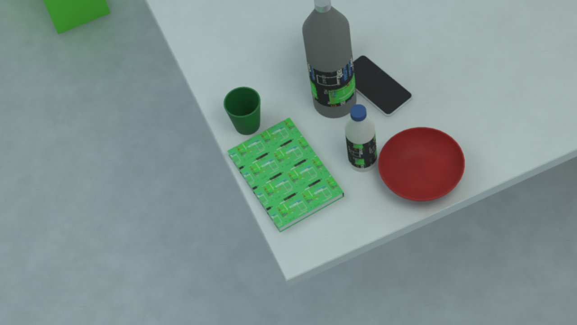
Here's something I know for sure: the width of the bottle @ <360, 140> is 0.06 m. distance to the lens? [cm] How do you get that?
Actual span: about 6.0 cm, as given
Opposite edges: (345, 139), (375, 136)
Span in pixels = sqrt((375 - 345)^2 + (139 - 136)^2) = 30 px
Focal length: about 1120 px
Distance from the camera = focal length * actual span / span in pixels = 1120 * 6.0 / 30 = 224.0 cm
